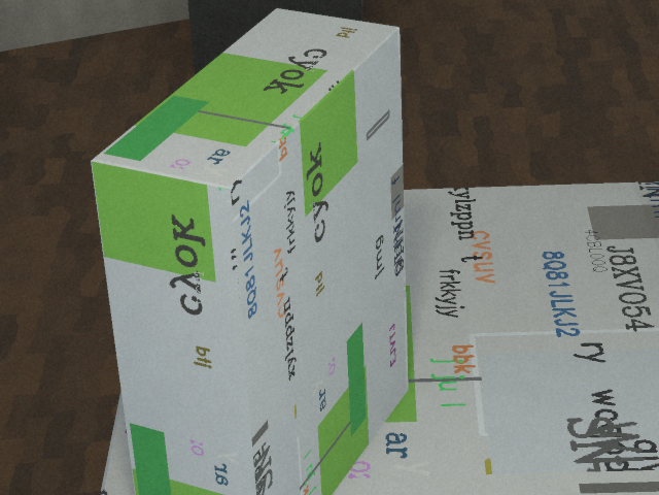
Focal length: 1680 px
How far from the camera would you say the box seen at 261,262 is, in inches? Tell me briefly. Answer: I'd say 27.1 inches.
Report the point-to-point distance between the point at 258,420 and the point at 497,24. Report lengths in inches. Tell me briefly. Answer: Around 92.6 inches, point to point.
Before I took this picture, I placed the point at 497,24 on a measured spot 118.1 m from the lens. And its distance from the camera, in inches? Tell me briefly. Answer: 118.1 m can't be right. It looks like about 118.1 inches.
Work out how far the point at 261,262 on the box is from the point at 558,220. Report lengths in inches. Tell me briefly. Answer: The distance is about 14.8 inches.
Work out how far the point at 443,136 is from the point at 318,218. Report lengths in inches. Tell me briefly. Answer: Straight line: 75.7 inches.
